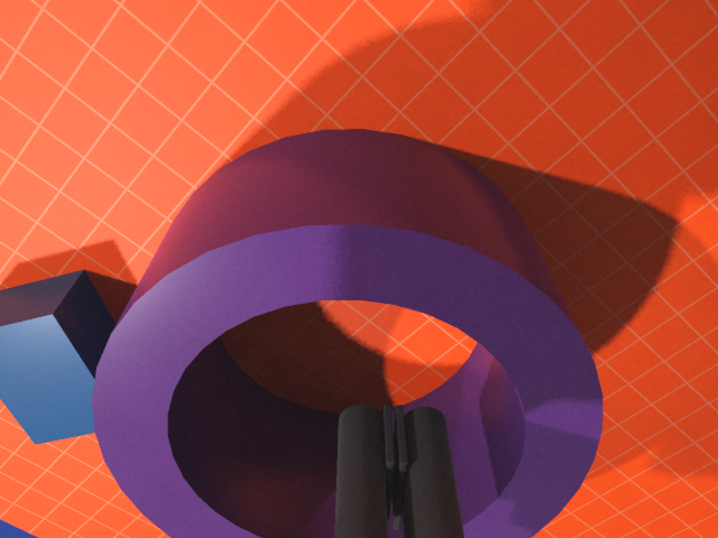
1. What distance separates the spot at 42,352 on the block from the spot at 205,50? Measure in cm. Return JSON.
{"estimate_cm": 8.5}
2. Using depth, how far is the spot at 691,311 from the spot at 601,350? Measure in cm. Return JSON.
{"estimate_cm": 2.6}
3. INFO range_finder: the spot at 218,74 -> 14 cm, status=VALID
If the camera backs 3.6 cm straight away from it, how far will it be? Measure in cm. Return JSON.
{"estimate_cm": 17.6}
